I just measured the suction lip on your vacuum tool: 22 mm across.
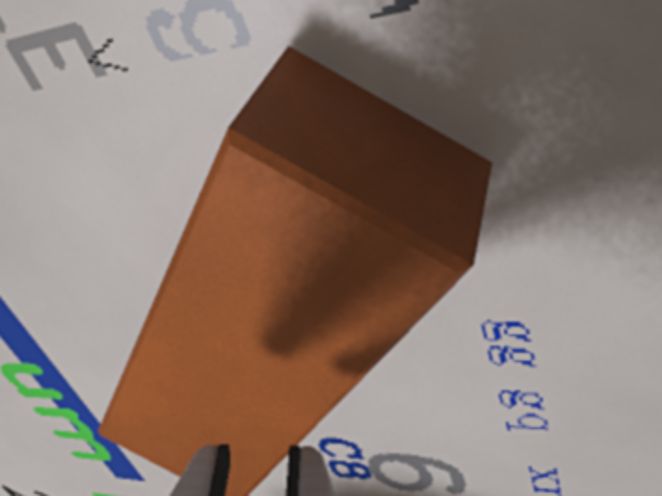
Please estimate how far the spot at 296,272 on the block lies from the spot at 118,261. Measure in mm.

~74 mm

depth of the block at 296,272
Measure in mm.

~104 mm

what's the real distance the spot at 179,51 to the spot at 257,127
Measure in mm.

~34 mm

